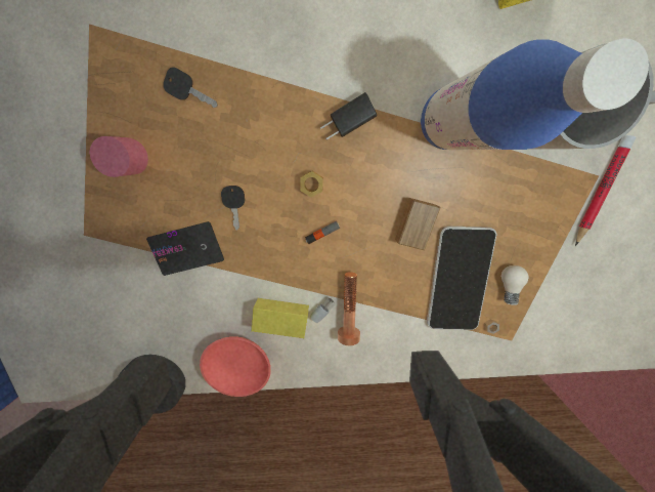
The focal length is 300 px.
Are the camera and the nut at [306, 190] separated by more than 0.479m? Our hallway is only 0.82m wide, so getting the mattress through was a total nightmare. No
